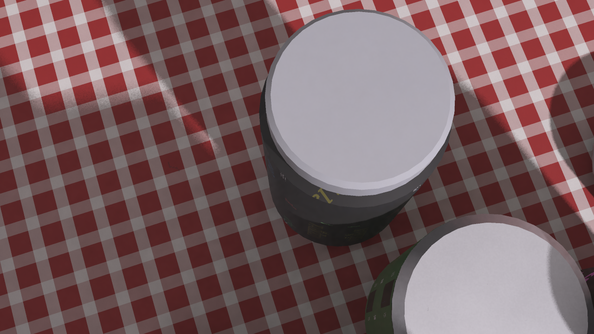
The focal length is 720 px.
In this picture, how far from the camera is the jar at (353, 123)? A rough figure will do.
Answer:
about 25 centimetres
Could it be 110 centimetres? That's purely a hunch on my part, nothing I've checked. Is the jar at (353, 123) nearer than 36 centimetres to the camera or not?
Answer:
yep
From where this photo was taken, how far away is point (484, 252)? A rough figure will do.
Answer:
about 26 centimetres
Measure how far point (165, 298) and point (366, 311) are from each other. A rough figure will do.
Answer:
about 10 centimetres
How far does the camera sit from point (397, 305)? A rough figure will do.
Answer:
about 26 centimetres
